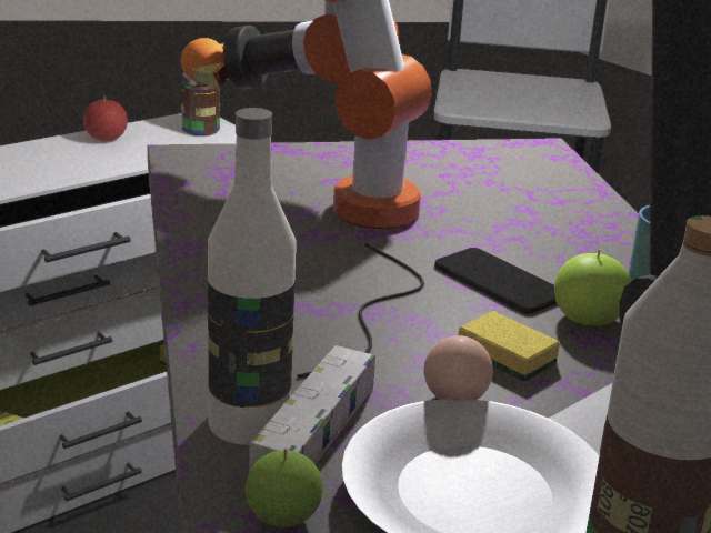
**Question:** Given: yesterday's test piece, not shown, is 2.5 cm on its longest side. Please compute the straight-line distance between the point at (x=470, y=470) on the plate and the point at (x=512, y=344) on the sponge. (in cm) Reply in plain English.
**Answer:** 19.9 cm

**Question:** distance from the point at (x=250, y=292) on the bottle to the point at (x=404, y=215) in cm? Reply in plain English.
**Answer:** The distance is about 54.5 cm.

